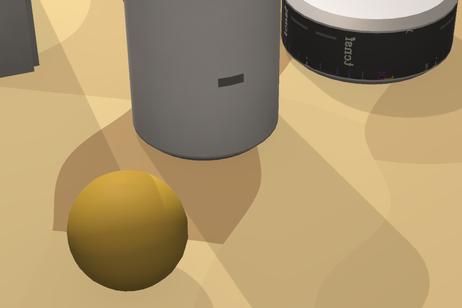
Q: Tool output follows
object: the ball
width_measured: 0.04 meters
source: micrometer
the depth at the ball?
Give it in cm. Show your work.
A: Physical span = 4.0 cm, as given
Edge pixels: (66, 230), (187, 230)
Span in the image = 187 − 66 = 121 px
Focal length ≈ 1110 px
Depth = focal length × physical span ÷ span in the image = 1110 × 4.0 ÷ 121 = 36.7 cm
